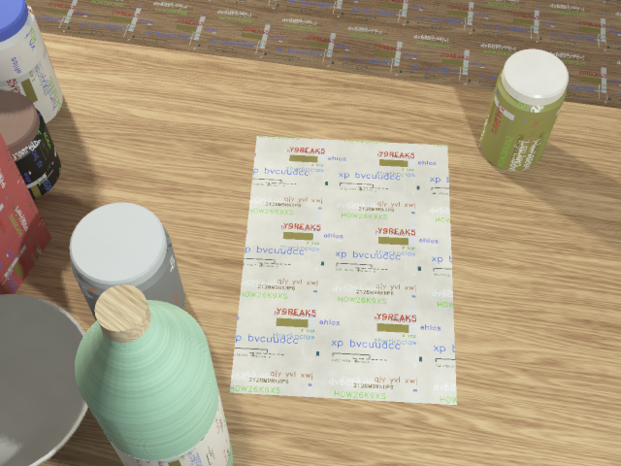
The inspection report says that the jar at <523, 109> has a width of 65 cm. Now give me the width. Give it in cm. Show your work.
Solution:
65 cm can't be right, so I'll go by the picture.
Distance ≈ 86.2 cm
Edge pixels: (492, 99), (555, 120)
Apparent span = √((555 − 492)² + (120 − 99)²) = 66 px
Focal length ≈ 860 px
Actual span = distance × apparent span ÷ focal length = 86.2 × 66 ÷ 860 = 6.6 cm
